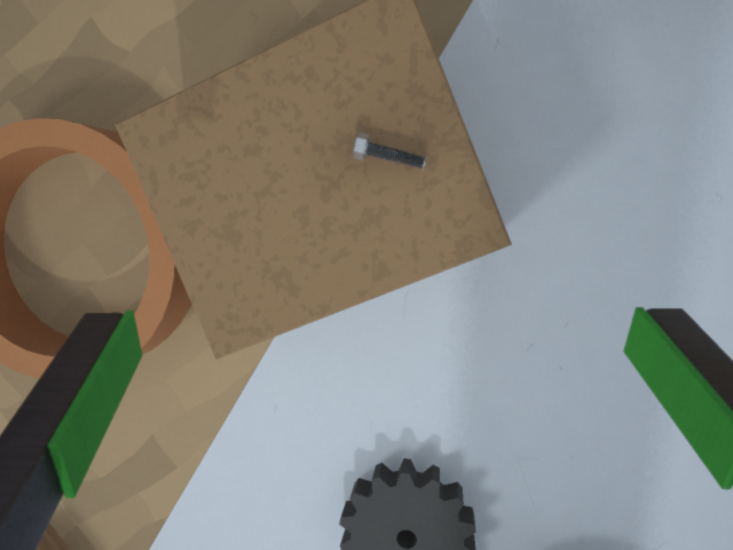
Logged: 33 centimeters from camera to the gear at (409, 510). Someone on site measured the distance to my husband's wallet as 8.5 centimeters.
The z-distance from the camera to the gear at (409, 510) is 33 centimeters.
